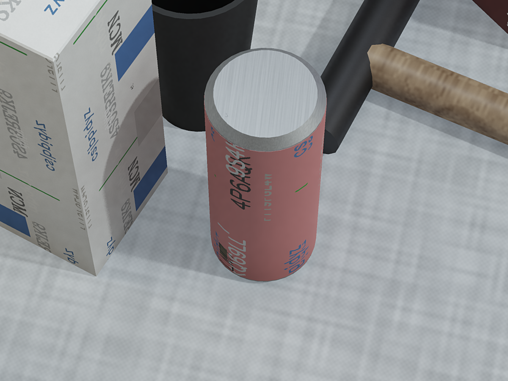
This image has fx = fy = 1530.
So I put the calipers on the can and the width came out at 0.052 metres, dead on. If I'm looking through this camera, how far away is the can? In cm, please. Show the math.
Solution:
Real span ≈ 5.2 cm (from the question)
Endpoints: (207, 164), (321, 164)
Span in the image = 321 - 207 = 114 px
Depth = focal length · real span / span in the image = 1530 · 5.2 / 114 = 69.8 cm
